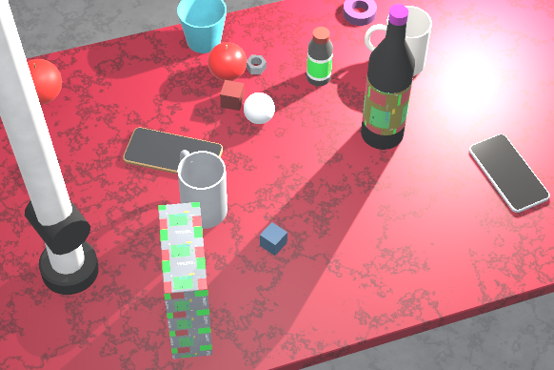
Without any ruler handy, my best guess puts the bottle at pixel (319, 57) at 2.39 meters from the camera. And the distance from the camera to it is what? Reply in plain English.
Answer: That's 2.02 meters.
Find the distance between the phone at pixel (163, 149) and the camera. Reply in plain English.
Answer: 1.98 meters or so.
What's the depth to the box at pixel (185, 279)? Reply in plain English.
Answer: 1.61 meters from the camera.
